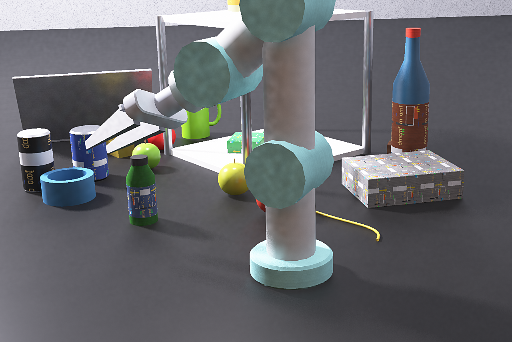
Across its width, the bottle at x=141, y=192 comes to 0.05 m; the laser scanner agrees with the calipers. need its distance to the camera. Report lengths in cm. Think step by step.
Physical size = 5.0 cm (from the question)
Edges: (127, 191), (155, 189)
Size in pixels = sqrt((155 - 127)^2 + (191 - 189)^2) = 28 px
Focal length ≈ 710 px
Distance = focal length * physical size / size in pixels = 710 * 5.0 / 28 = 126.8 cm
